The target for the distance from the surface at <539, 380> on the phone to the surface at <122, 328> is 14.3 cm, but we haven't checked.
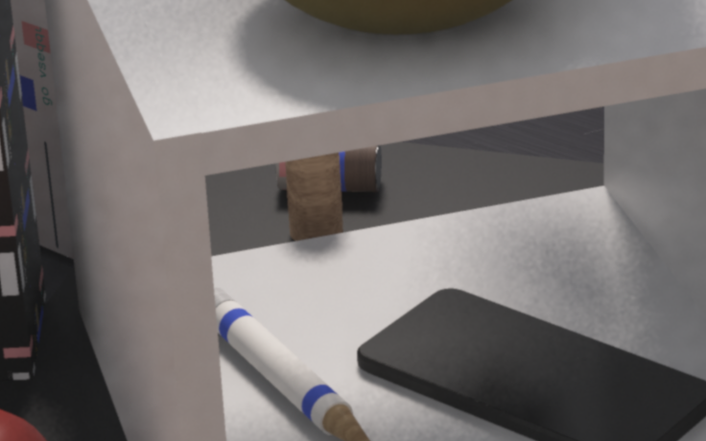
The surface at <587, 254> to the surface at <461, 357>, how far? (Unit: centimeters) 11.4
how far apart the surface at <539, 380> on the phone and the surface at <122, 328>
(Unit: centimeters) 17.8
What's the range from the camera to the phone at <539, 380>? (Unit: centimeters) 108.5
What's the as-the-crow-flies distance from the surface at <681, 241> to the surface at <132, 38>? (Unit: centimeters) 31.4
